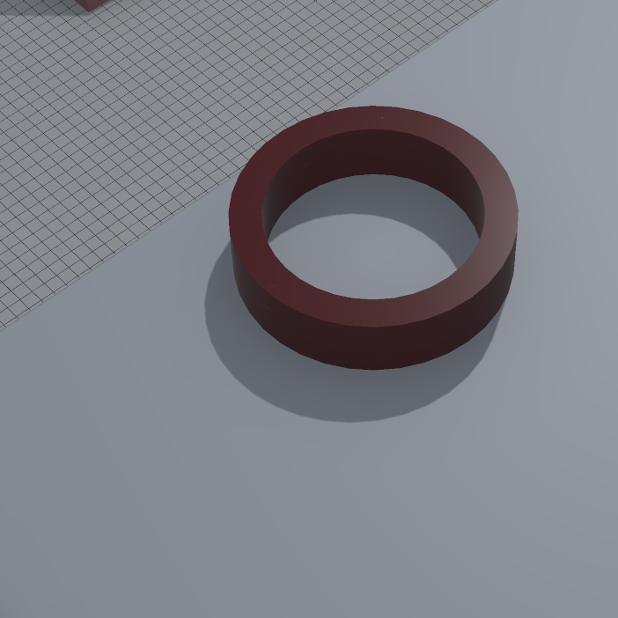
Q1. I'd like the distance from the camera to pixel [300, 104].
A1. around 155 centimetres

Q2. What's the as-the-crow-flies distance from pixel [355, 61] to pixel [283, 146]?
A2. around 94 centimetres

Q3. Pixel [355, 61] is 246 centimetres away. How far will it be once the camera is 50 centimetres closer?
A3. 196 centimetres

